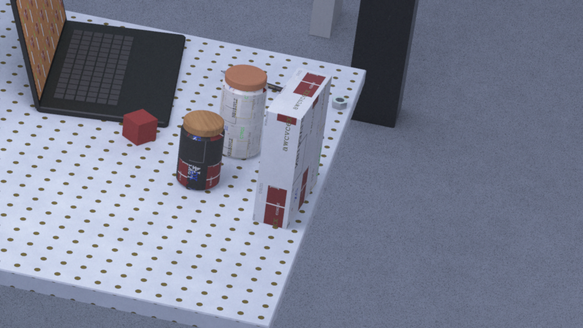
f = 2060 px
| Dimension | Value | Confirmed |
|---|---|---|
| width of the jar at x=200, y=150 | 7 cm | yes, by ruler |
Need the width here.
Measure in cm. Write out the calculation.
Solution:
Actual span = 7.0 cm (as stated)
So the width is 7.0 cm.
